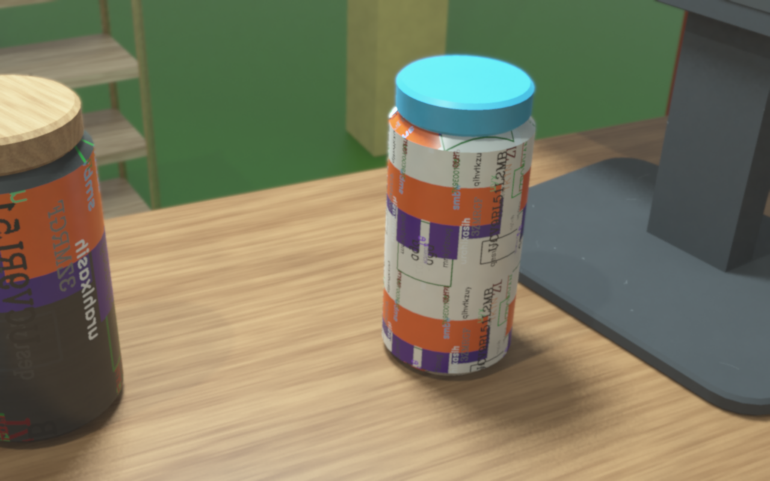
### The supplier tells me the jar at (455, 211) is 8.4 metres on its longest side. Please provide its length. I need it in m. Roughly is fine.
About 0.15 metres, going by the photo. Is 8.4 metres a typo?

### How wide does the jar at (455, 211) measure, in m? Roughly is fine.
about 0.06 metres

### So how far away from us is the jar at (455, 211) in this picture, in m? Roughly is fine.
about 0.42 metres

